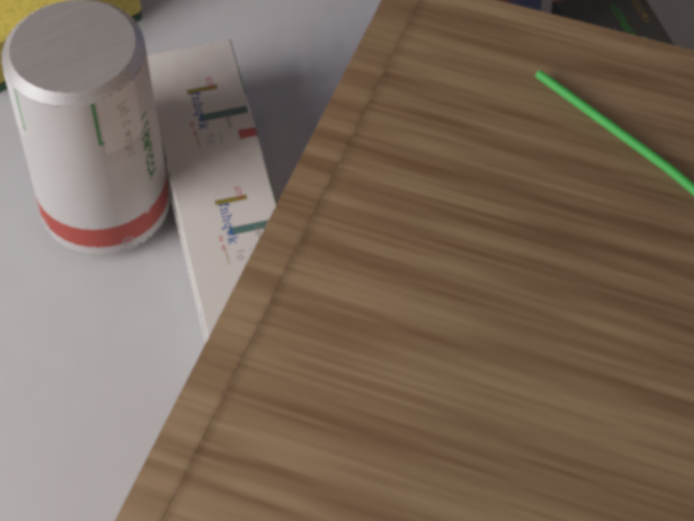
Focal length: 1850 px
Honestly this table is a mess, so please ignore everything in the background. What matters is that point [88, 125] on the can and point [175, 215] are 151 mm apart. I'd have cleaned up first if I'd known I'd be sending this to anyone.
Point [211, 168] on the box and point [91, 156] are 102 mm apart.
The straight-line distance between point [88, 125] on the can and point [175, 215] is 151 mm.
